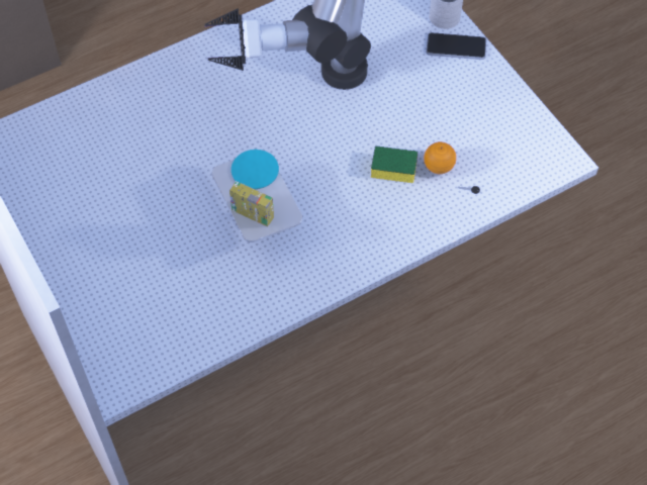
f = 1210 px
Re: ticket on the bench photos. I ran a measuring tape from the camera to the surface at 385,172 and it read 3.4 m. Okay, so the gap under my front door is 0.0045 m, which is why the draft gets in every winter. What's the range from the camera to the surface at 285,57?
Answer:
Depth: 3.67 m.
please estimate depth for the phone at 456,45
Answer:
The depth is 3.68 m.
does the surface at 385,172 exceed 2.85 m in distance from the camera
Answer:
Yes.
